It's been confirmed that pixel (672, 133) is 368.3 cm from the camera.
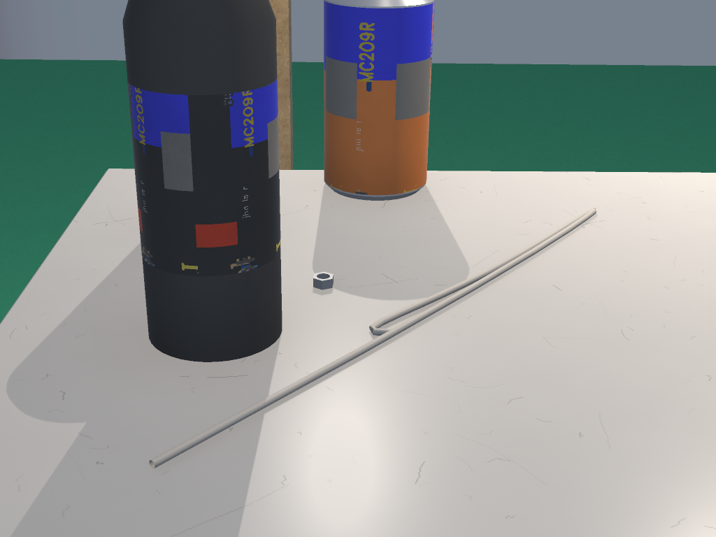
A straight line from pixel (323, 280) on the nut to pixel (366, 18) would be 16.8 cm long.
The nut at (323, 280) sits 47.8 cm from the camera.
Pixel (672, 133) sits 368.3 cm from the camera.
